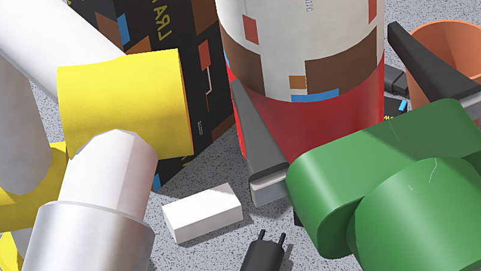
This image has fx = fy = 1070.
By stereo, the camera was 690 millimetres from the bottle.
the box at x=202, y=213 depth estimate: 1265 millimetres
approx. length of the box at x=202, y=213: 89 millimetres
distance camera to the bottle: 690 millimetres
